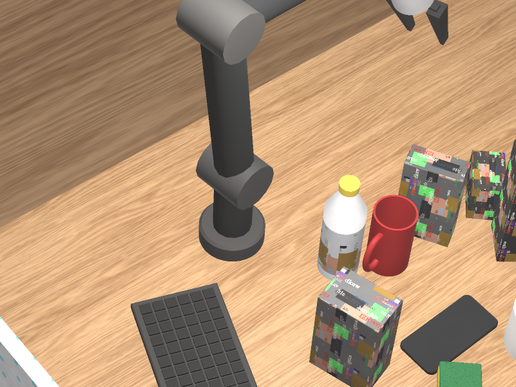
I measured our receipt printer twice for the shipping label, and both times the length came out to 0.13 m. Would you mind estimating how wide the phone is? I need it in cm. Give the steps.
Distance from the camera ~ 223.6 cm
Edges: (435, 316), (462, 352)
Size in pixels = sqrt((462 - 435)**2 + (352 - 316)**2) = 45 px
Focal length ~ 1520 px
True size = distance from the camera * size in pixels / focal length = 223.6 * 45 / 1520 = 6.6 cm
